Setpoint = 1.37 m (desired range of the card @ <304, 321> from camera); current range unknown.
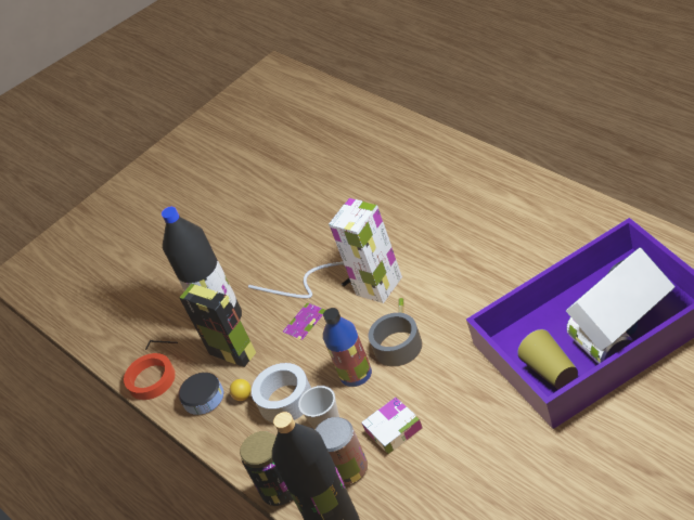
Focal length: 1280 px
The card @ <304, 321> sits 2.59 m from the camera.
